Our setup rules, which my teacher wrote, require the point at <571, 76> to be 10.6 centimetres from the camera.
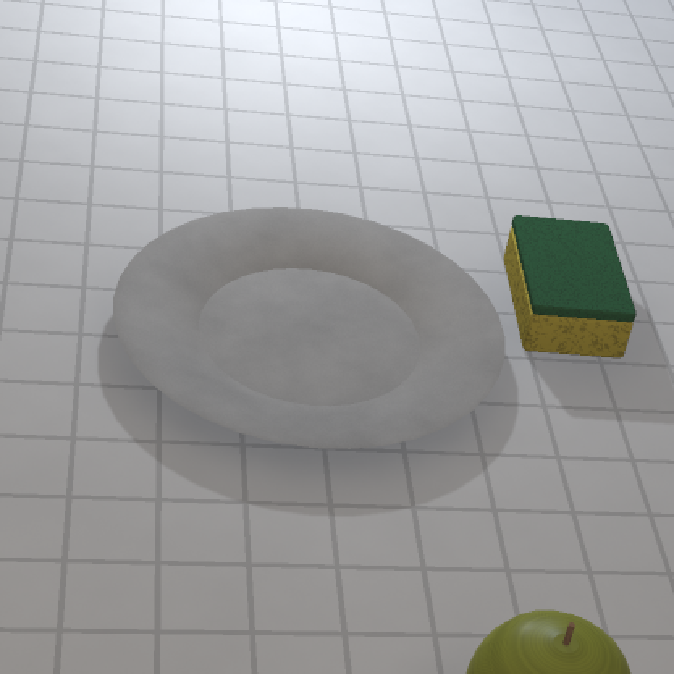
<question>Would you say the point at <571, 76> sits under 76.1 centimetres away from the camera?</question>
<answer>No.</answer>
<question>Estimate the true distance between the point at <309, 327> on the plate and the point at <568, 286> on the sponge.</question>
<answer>Just about 13.8 centimetres.</answer>
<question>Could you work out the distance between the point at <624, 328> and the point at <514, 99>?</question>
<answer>Roughly 27.4 centimetres.</answer>
